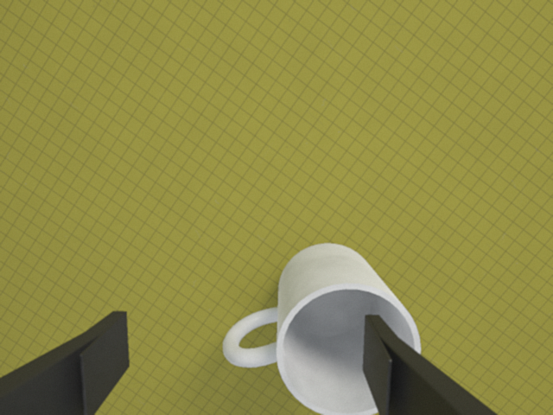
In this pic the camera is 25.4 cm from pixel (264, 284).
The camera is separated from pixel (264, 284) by 25.4 cm.
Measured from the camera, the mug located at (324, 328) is 25.4 cm away.
